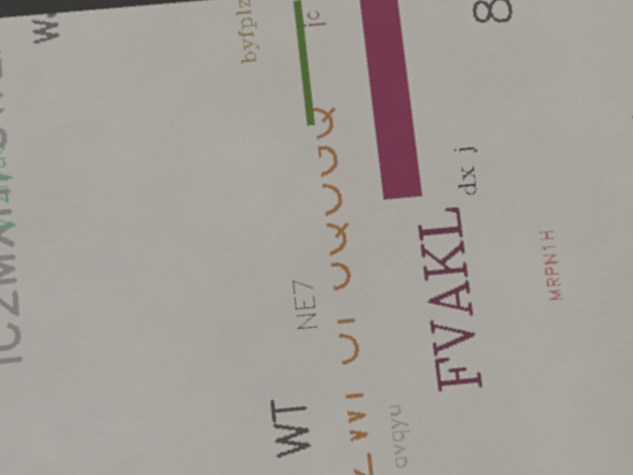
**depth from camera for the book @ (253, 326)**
roughly 379 millimetres

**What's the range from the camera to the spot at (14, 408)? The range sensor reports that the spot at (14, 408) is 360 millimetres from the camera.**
360 millimetres

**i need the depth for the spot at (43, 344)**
roughly 364 millimetres

